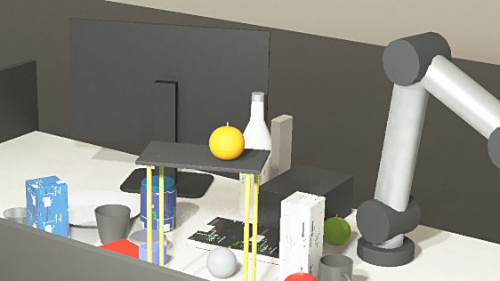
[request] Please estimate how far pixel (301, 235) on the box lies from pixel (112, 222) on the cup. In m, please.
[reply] About 0.47 meters.
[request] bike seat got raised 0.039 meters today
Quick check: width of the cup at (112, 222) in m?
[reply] About 0.07 meters.
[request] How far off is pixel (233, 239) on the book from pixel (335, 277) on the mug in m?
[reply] About 0.36 meters.
